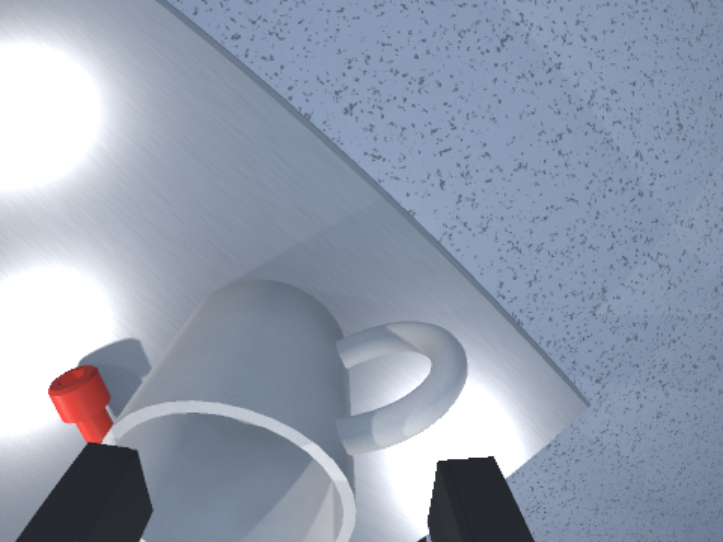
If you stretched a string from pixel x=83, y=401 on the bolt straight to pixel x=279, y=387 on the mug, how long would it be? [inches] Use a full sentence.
The straight-line distance between pixel x=83, y=401 on the bolt and pixel x=279, y=387 on the mug is 4.2 inches.

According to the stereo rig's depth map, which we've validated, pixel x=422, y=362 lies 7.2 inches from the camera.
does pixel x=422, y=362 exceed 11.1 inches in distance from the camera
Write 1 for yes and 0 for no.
0

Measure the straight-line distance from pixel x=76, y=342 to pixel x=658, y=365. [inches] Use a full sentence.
Measured point to point, pixel x=76, y=342 and pixel x=658, y=365 are 55.3 inches apart.

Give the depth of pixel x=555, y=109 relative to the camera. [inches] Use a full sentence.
Seen from the camera, pixel x=555, y=109 lies at a depth of 36 inches.

